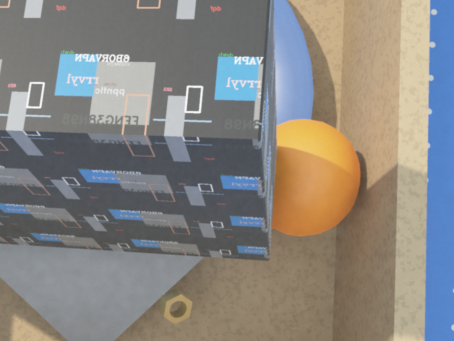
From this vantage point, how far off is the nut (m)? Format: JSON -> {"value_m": 0.446}
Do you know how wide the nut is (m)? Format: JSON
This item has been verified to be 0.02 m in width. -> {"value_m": 0.02}
